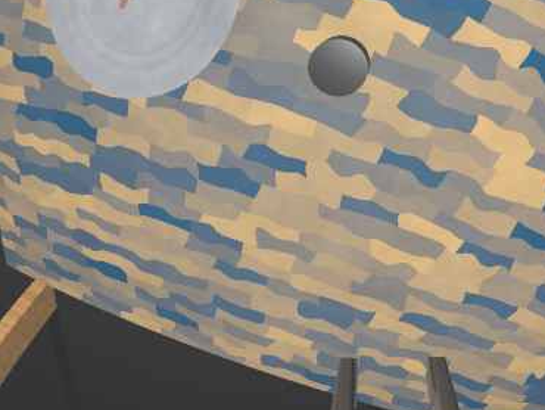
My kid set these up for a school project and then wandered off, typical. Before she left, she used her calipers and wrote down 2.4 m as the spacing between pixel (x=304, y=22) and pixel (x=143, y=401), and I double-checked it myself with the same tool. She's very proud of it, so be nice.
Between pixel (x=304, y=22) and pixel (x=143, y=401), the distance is 2.4 m.
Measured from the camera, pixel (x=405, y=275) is 0.468 m away.
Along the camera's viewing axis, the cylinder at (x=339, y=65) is 0.355 m out.
